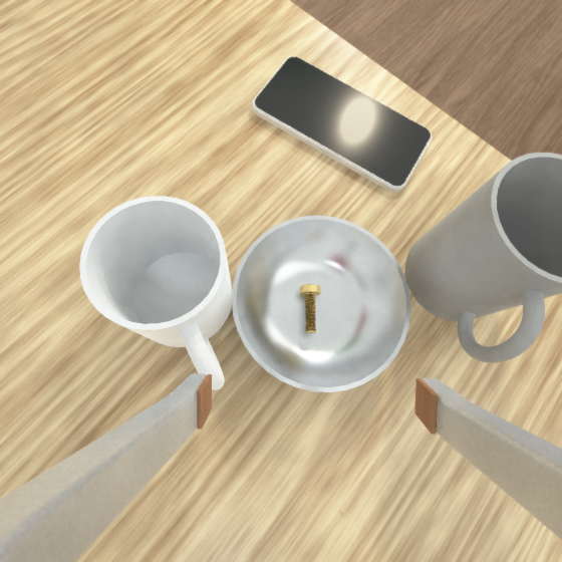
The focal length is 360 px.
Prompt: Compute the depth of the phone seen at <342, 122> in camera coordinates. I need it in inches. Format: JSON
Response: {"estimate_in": 12.4}

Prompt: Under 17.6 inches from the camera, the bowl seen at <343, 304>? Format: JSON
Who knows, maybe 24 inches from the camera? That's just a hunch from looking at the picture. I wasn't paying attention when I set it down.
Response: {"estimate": true}

